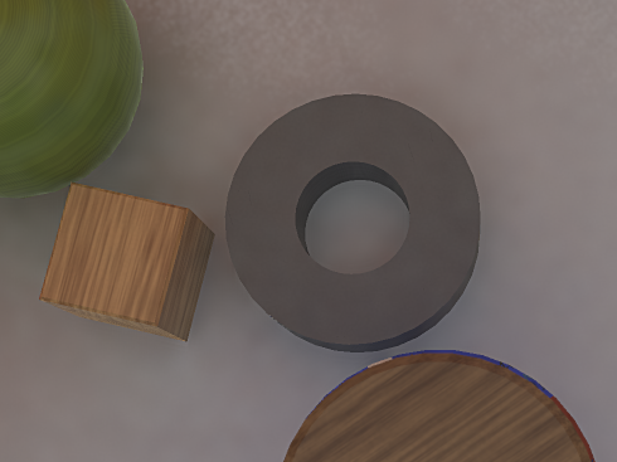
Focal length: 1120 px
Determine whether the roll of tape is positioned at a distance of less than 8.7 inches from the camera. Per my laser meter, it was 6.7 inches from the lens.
yep
